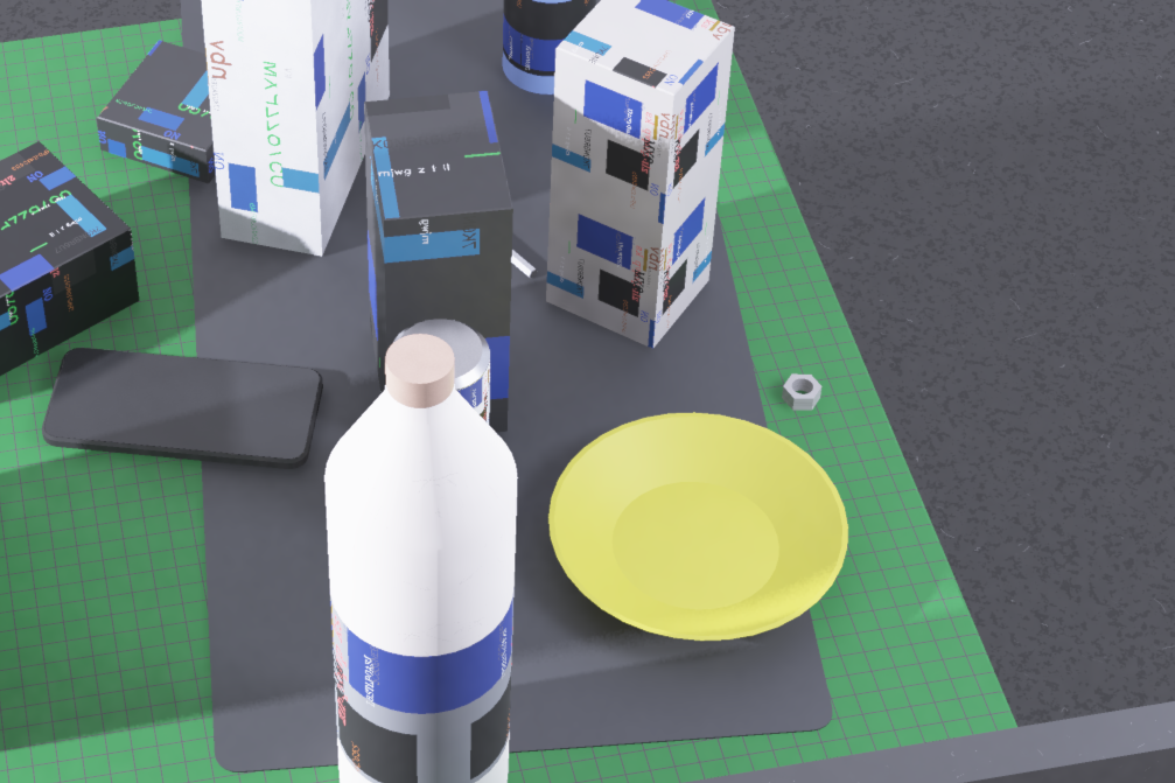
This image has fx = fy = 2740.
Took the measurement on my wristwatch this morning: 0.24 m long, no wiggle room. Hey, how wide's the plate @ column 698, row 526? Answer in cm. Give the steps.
Distance ≈ 150.5 cm
Edges: (550, 526), (847, 526)
Size in pixels = 847 − 550 = 297 px
Real size = distance × size in pixels ÷ focal length = 150.5 × 297 ÷ 2740 = 16.3 cm
